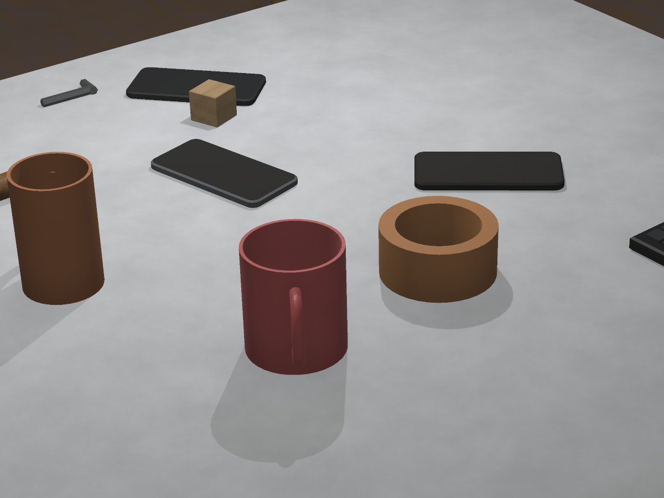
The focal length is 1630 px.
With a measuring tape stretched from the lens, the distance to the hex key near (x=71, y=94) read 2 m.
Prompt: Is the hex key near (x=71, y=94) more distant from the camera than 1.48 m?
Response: Yep.

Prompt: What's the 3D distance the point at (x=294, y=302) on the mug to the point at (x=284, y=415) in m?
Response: 0.1

